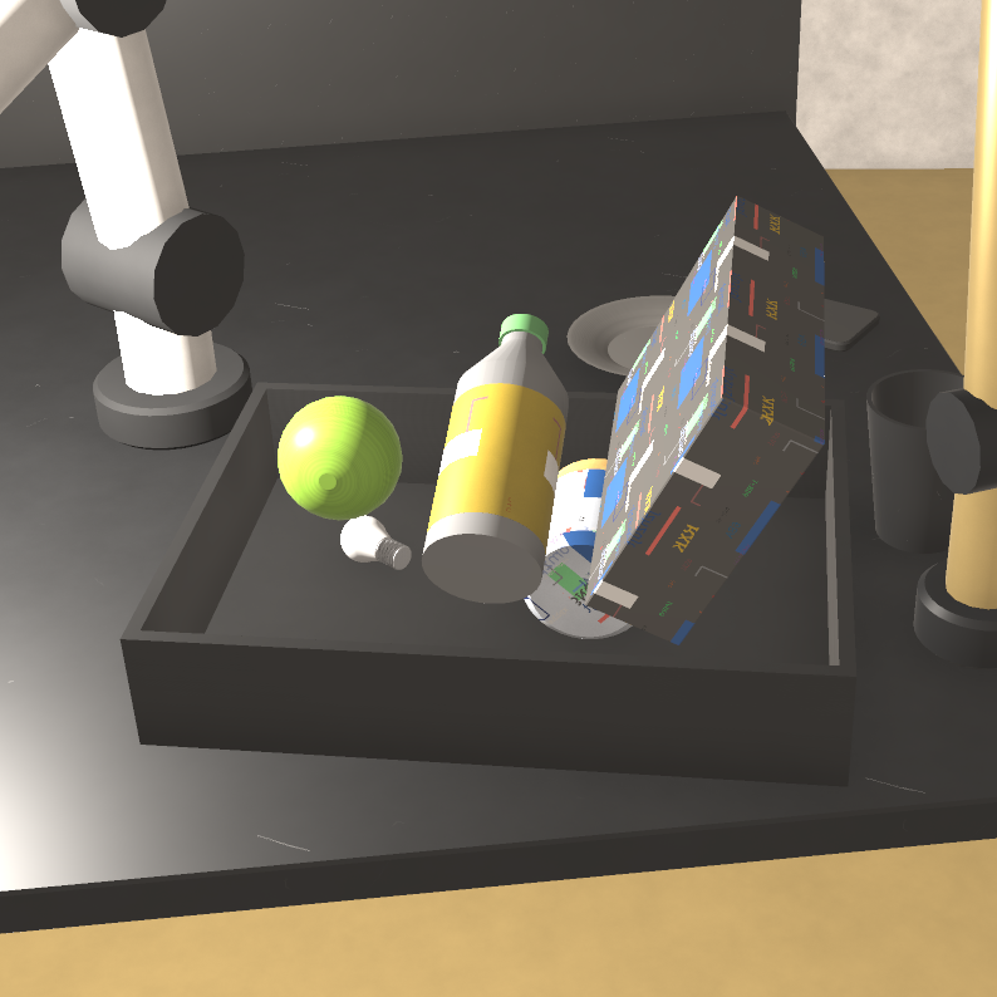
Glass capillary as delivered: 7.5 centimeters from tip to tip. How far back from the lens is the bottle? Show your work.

Real span ≈ 6.8 cm
Opposite edges: (445, 448), (559, 467)
Span in the image = √((559 - 445)² + (467 - 448)²) = 116 px
Focal length ≈ 1800 px
Distance from the camera = focal length · real span / span in the image = 1800 · 6.8 / 116 = 105.5 cm
